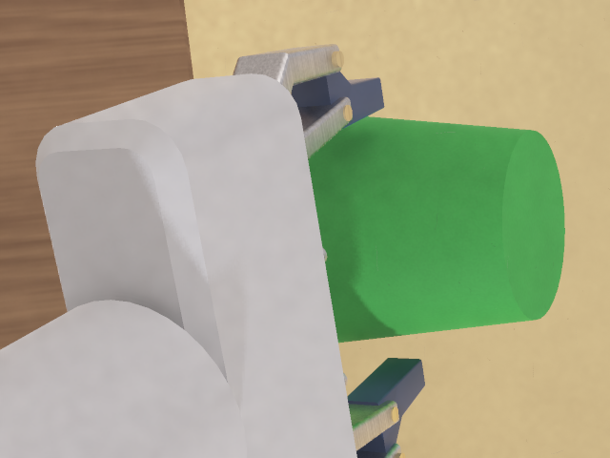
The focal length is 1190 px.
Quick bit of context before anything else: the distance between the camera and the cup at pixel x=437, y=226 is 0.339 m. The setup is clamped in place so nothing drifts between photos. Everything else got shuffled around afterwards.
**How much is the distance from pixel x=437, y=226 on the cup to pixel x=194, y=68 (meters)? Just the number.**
0.9

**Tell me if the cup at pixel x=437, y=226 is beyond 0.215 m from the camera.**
yes

